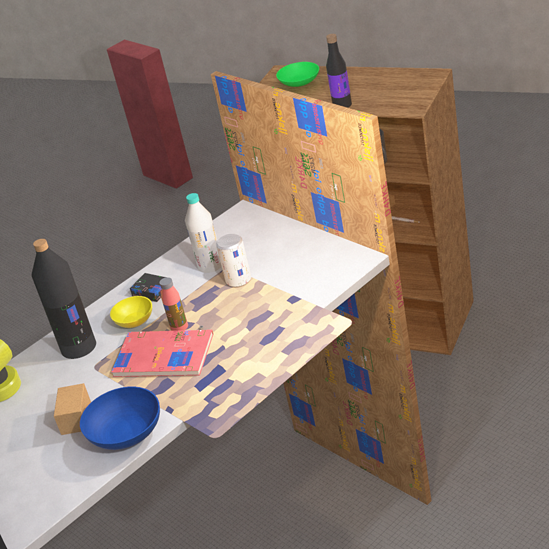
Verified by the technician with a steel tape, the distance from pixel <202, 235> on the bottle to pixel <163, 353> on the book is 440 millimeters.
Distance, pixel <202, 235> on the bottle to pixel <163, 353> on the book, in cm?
44

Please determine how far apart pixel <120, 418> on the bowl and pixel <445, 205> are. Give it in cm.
192

